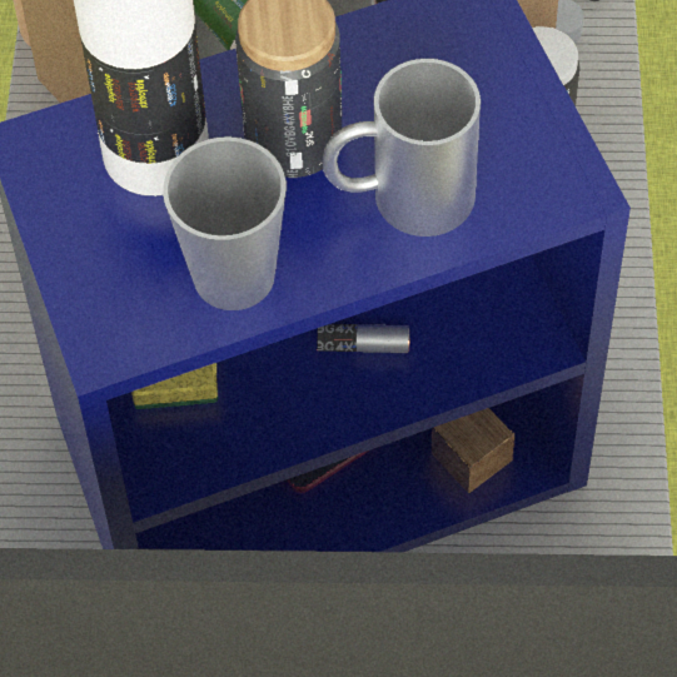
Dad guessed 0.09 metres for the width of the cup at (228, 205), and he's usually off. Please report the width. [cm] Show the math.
Depth ≈ 145.0 cm
Edges: (173, 223), (280, 223)
Size in pixels = 280 − 173 = 107 px
Focal length ≈ 2260 px
Actual size = depth × size in pixels / focal length = 145.0 × 107 / 2260 = 6.9 cm
